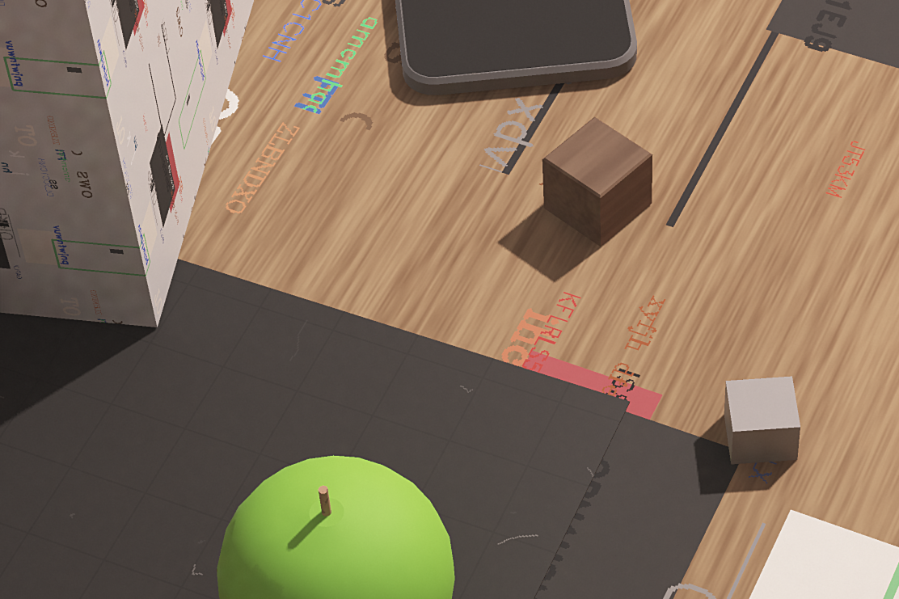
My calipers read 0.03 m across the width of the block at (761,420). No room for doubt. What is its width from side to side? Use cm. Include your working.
Real size: about 3.0 cm (your figure)
Answer: 3.0 cm
